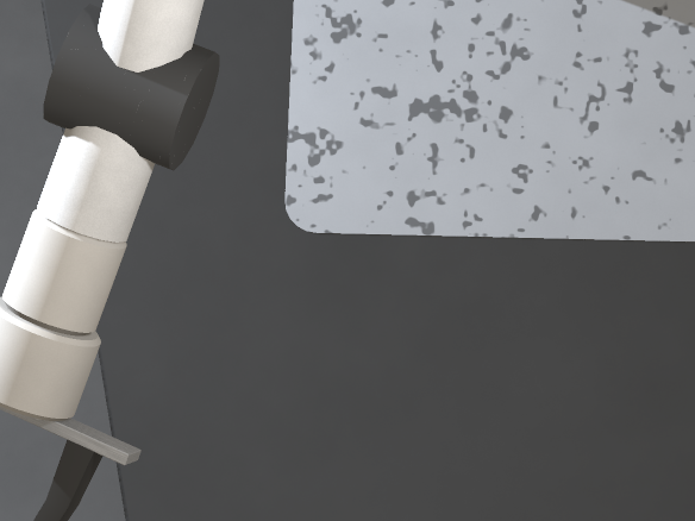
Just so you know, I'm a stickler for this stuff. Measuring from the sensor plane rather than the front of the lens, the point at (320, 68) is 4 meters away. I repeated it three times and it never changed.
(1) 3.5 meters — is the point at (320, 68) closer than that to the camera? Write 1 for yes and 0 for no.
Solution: 0
